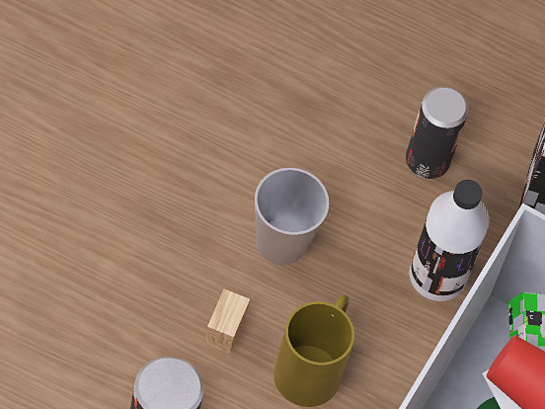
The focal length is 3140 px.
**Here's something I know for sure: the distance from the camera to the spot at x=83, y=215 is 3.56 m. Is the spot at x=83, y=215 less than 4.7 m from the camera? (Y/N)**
Y.

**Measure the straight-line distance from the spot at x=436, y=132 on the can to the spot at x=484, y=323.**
0.22 m.

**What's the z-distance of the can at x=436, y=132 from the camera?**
3.53 m.

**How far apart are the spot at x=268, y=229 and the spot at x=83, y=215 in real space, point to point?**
0.23 m.

